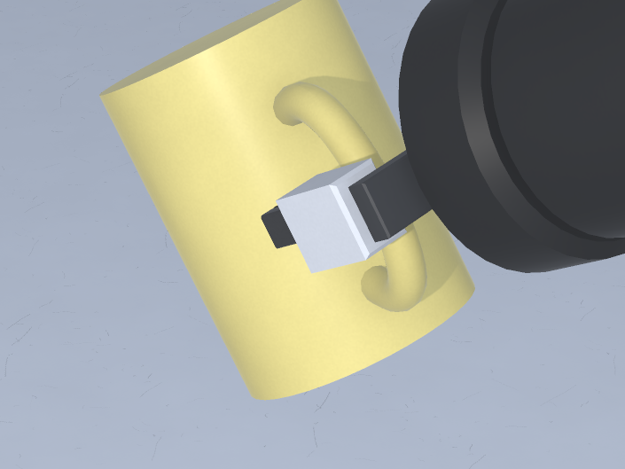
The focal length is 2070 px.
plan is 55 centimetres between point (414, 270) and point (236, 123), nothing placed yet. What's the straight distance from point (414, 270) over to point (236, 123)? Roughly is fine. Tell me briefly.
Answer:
Approximately 6 centimetres.
